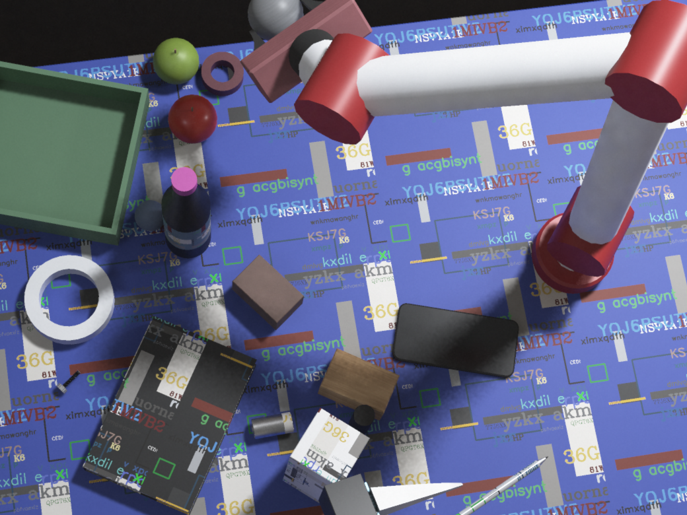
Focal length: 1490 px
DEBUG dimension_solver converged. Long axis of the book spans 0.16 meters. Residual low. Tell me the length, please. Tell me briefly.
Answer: 0.16 meters.
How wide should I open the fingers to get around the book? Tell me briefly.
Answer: 0.11 meters wide.
